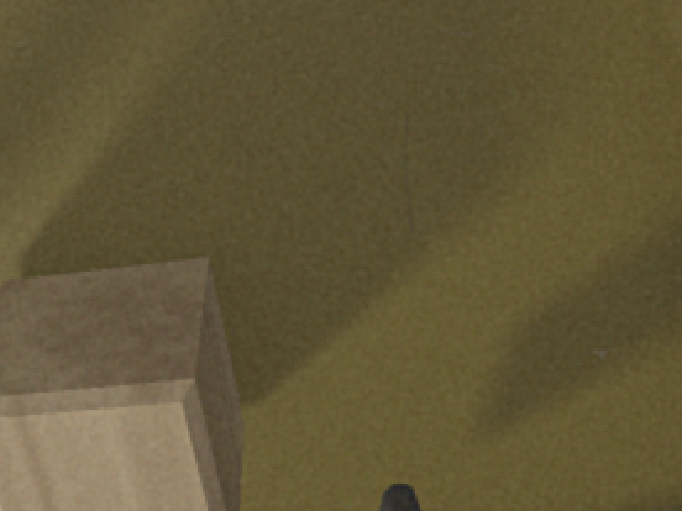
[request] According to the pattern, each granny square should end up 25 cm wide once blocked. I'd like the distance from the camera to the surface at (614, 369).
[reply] 11.5 cm
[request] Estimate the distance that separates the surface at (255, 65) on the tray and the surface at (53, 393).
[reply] 3.4 cm
